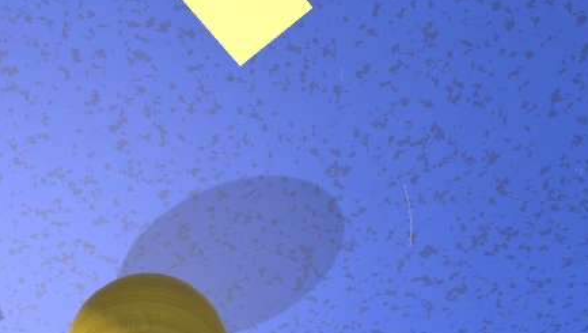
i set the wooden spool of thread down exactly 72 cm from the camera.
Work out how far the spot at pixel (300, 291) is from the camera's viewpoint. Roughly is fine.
Roughly 34 cm.

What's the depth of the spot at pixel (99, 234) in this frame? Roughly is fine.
Its depth is about 32 cm.

